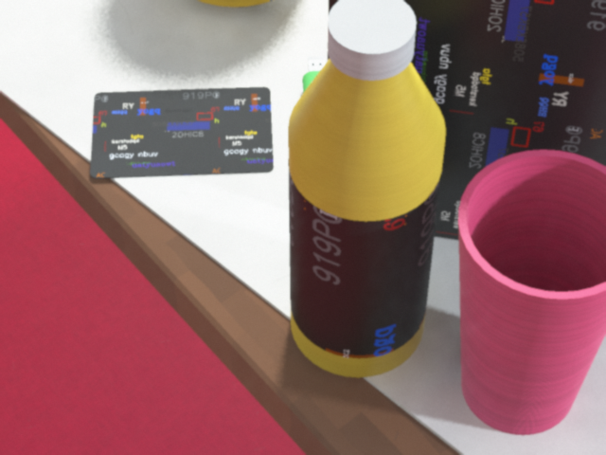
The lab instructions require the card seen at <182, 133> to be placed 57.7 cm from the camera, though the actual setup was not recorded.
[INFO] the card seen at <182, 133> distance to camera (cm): 72.2
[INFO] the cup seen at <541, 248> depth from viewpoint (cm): 60.4
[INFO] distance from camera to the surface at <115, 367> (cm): 166
